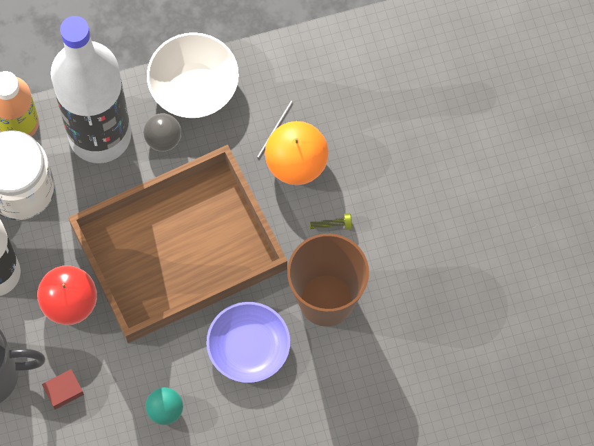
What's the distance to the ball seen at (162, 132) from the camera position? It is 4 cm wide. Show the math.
Physical span = 4.0 cm (as stated)
Endpoints: (149, 119), (175, 145)
Span in the image = √((175 − 149)² + (145 − 119)²) = 37 px
Focal length ≈ 2040 px
Distance = focal length × physical span / span in the image = 2040 × 4.0 / 37 = 220.5 cm
